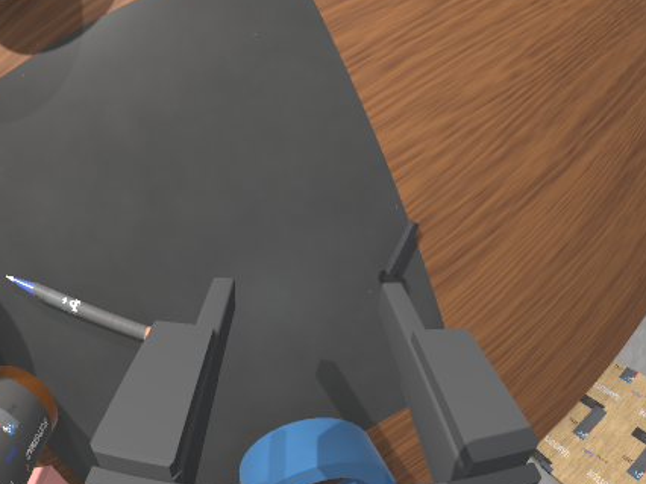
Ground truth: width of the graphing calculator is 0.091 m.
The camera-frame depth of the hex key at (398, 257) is 0.235 m.
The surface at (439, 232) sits 0.249 m from the camera.
